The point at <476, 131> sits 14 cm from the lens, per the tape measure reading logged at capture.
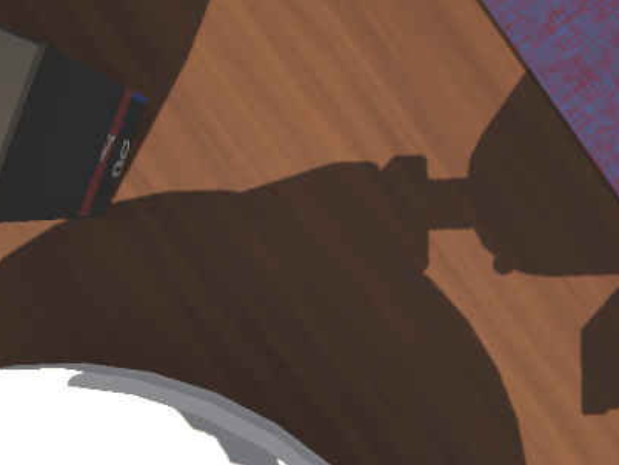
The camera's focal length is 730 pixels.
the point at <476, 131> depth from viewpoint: 14 cm
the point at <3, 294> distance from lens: 14.5 cm
